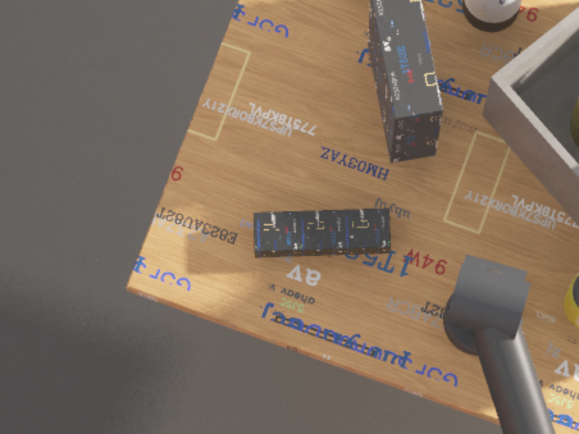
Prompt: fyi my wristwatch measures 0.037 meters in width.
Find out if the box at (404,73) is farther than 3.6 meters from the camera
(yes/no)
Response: No.

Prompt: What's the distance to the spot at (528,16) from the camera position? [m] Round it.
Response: 3.1

